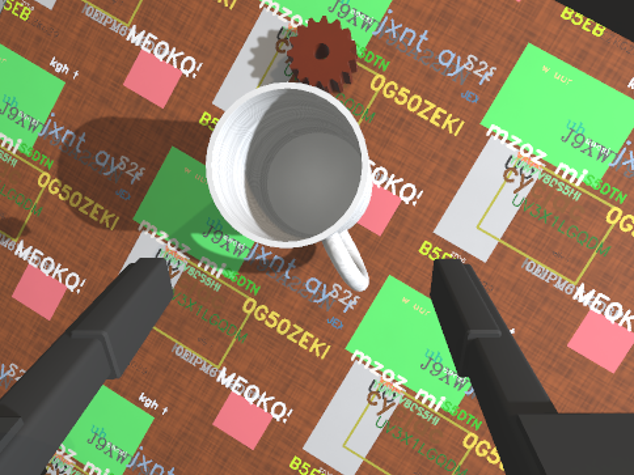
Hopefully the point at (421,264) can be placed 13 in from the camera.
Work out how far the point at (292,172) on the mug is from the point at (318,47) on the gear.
3.4 in
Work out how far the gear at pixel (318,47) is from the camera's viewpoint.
10.6 in
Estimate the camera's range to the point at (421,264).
11.1 in
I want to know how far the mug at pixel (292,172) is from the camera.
11.4 in
